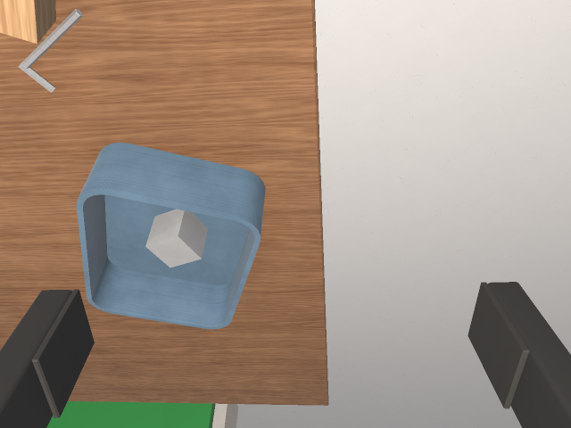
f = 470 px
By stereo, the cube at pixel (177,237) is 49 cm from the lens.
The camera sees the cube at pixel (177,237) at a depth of 49 cm.
